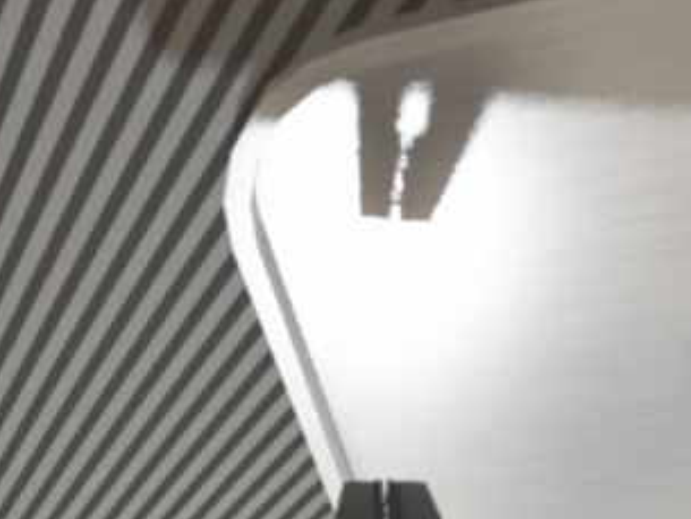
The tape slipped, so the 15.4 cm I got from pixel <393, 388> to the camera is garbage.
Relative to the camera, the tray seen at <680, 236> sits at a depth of 16.4 cm.
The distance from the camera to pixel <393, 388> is 19.6 cm.
